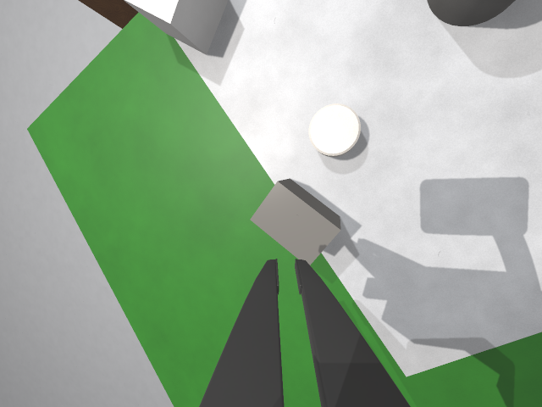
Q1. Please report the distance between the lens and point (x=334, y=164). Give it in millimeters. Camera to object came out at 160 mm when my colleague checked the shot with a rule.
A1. 160

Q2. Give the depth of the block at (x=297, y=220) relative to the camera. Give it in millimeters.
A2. 134

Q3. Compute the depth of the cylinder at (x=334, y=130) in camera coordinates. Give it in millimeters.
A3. 139

